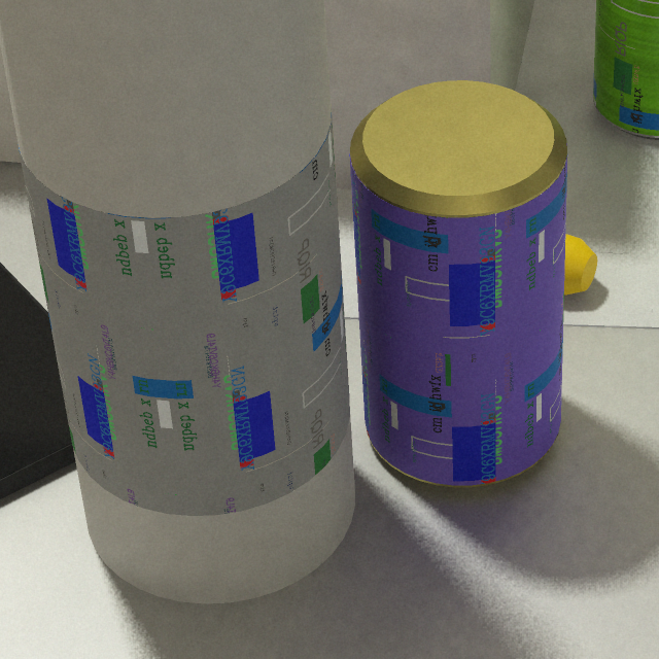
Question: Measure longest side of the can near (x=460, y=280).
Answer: about 132mm

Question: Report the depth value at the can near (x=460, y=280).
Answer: about 666mm

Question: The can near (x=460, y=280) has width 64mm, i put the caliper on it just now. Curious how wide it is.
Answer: 64mm

